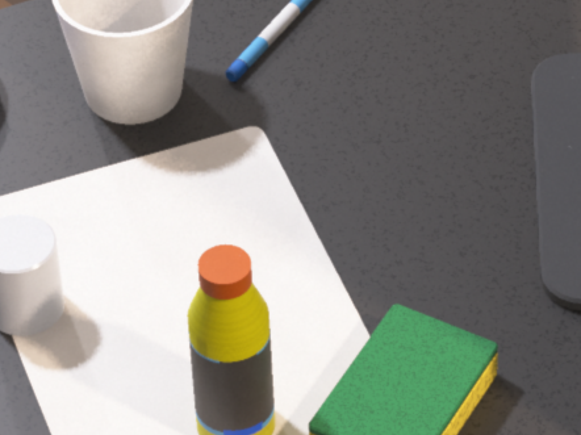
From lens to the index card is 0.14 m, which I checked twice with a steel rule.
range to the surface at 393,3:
1.94 m
